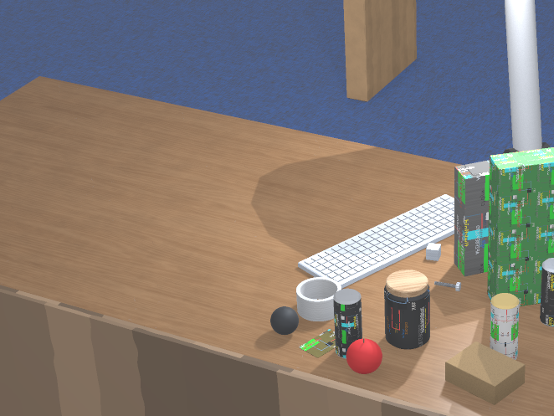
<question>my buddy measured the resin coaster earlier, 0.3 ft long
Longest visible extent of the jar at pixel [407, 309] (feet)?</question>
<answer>Somewhere around 0.5 ft.</answer>
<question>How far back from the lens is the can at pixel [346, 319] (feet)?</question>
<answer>Maybe 9.4 ft.</answer>
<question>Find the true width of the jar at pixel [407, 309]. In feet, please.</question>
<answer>Probably around 0.3 ft.</answer>
